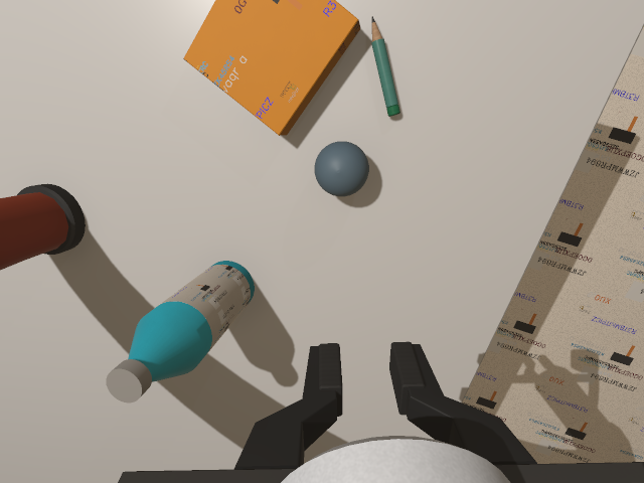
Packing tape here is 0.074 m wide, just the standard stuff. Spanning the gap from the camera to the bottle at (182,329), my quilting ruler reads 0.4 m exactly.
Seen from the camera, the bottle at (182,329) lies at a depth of 0.4 m.
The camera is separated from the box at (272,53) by 0.45 m.
